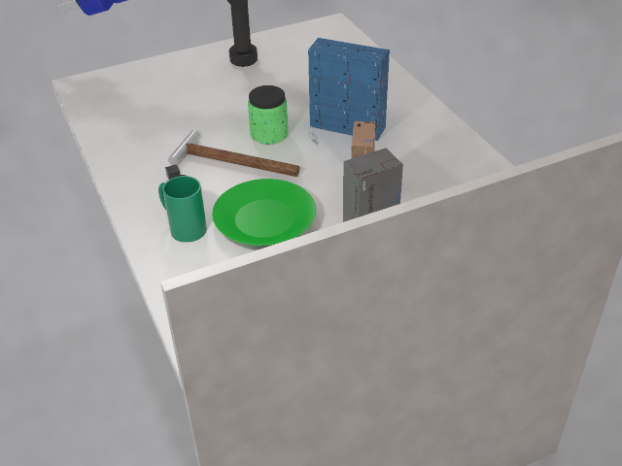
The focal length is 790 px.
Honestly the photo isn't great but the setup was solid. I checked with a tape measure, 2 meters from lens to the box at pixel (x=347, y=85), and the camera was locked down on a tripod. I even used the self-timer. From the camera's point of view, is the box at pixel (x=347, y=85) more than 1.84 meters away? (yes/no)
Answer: Yes.
